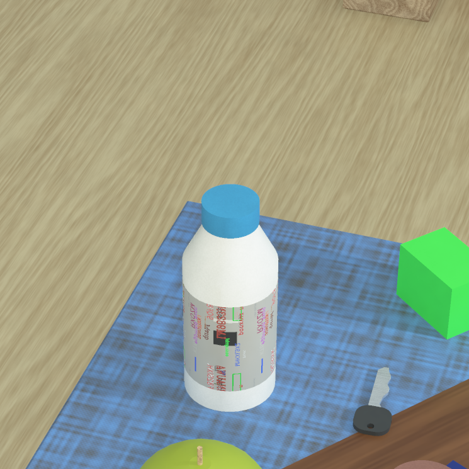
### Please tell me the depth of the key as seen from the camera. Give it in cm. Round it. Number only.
92

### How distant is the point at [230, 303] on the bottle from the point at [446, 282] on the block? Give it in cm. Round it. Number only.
14

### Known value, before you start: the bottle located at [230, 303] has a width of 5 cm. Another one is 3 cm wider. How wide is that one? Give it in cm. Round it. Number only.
8

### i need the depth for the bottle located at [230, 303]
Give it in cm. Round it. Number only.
88

